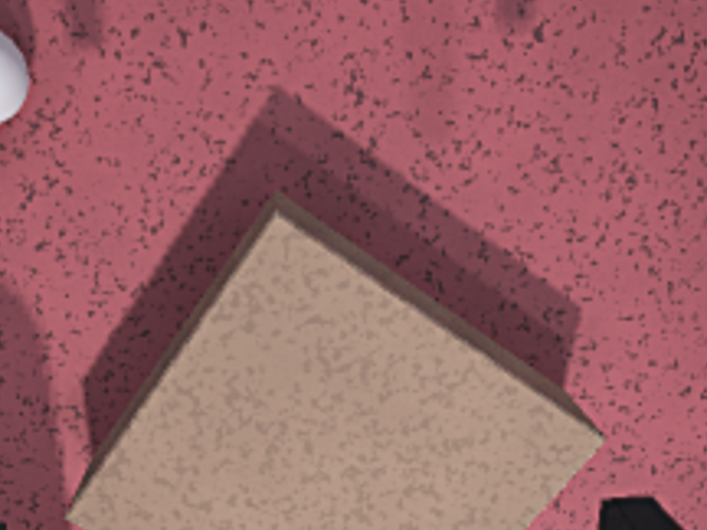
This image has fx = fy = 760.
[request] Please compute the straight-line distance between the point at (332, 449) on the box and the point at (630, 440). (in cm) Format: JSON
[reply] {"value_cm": 9.9}
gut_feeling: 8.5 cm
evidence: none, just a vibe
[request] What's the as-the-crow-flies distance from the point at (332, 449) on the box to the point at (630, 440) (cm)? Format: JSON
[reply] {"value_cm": 9.9}
